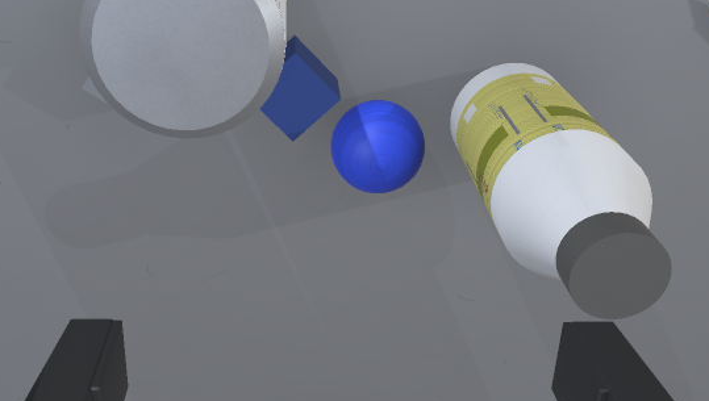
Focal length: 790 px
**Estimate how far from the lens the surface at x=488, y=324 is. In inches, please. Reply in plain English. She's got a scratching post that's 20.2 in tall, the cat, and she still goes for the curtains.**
Estimated at 16 in.

